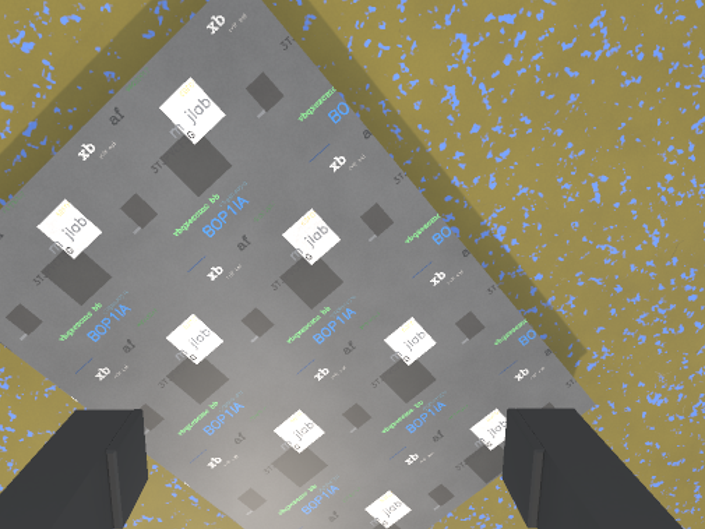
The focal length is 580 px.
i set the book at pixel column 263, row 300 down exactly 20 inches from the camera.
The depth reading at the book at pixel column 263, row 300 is 20 inches.
